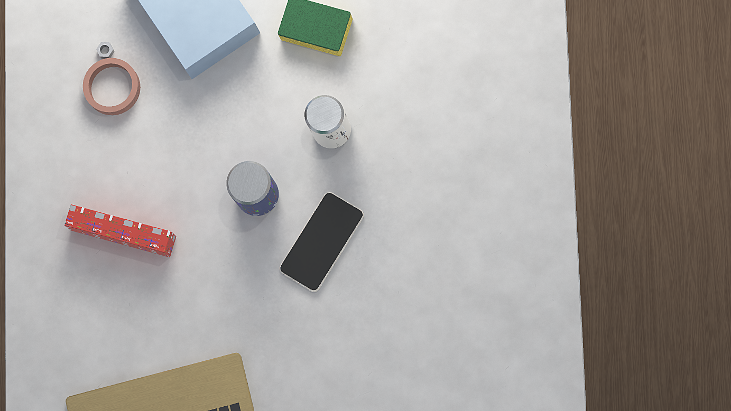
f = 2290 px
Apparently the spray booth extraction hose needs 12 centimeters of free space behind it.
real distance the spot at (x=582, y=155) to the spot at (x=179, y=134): 110 centimeters
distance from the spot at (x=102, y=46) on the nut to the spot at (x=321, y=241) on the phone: 52 centimeters
